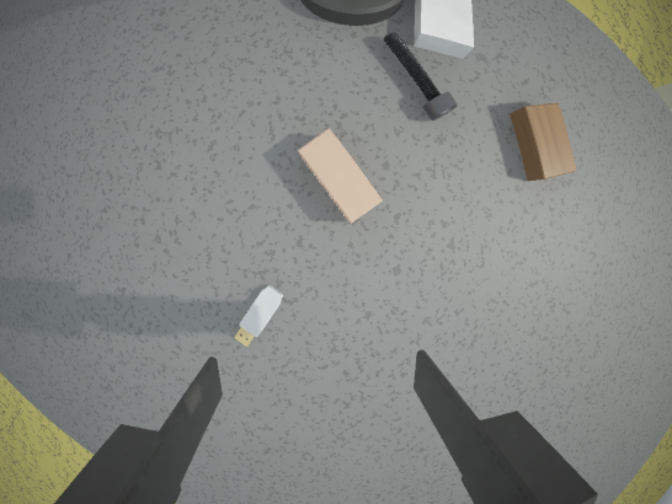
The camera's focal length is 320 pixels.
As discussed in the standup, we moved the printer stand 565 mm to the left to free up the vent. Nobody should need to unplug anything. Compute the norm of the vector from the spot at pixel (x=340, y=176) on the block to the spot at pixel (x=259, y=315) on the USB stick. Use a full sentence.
As the crow flies, the spot at pixel (x=340, y=176) on the block to the spot at pixel (x=259, y=315) on the USB stick is 112 mm.
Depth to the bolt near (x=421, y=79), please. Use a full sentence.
The depth of the bolt near (x=421, y=79) is 190 mm.
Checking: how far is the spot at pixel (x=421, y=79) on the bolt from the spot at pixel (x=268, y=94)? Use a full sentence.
The distance from the spot at pixel (x=421, y=79) on the bolt to the spot at pixel (x=268, y=94) is 109 mm.
